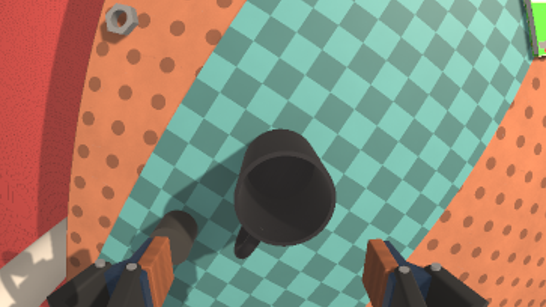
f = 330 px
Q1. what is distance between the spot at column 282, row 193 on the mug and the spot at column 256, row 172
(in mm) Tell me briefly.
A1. approx 30 mm

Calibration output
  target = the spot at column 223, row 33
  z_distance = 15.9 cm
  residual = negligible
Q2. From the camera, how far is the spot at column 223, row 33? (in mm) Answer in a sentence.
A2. That's given as 159 mm.

